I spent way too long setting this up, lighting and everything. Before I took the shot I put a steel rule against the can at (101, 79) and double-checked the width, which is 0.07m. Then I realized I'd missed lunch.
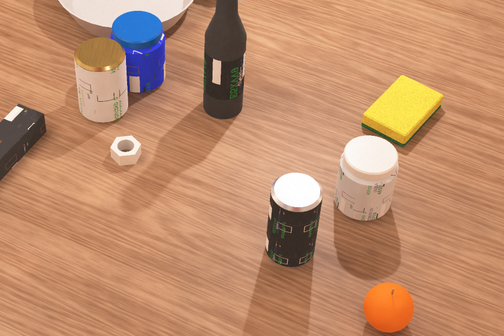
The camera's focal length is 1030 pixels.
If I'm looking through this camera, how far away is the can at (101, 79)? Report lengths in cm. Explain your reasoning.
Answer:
Physical span ≈ 7.0 cm (given)
Edges: (76, 81), (126, 78)
Span in the image = √((126 - 76)² + (81 - 78)²) = 50 px
Distance = focal length × physical span / span in the image = 1030 × 7.0 / 50 = 144.2 cm
